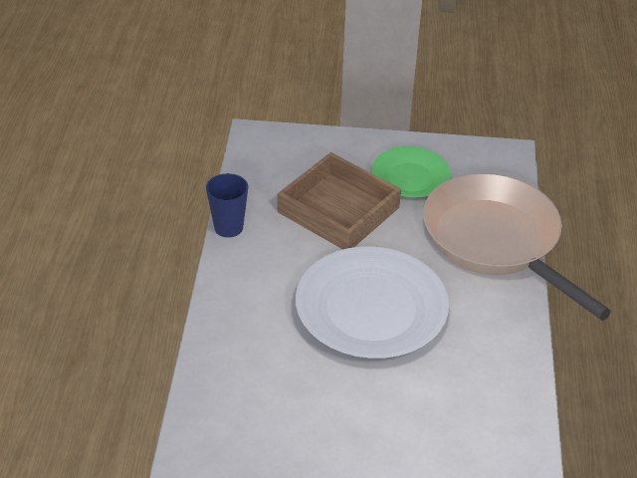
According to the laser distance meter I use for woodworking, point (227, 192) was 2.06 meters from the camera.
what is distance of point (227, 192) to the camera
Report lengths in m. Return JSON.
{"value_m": 2.06}

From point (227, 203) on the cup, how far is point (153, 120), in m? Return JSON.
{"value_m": 1.81}

